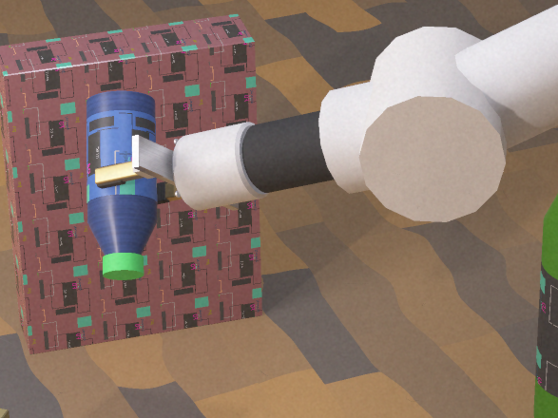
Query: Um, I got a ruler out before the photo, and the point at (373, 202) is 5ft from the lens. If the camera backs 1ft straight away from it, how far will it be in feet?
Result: 6ft
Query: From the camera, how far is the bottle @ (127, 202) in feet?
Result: 4ft
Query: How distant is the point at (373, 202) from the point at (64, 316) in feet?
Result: 1ft
